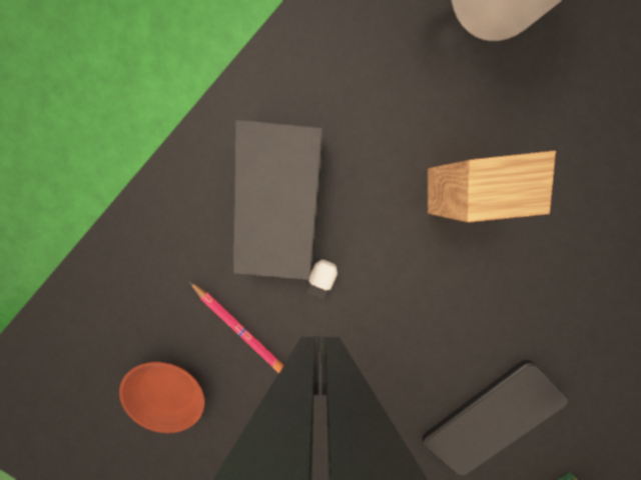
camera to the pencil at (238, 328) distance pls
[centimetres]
24.4 cm.
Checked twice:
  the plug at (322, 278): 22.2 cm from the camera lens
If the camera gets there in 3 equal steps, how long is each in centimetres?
That comes to 7.4 cm.
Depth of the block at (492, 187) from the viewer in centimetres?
16 cm.
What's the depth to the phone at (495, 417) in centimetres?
Depth: 26.5 cm.
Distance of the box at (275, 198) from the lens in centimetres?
The camera is 18.9 cm from the box at (275, 198).
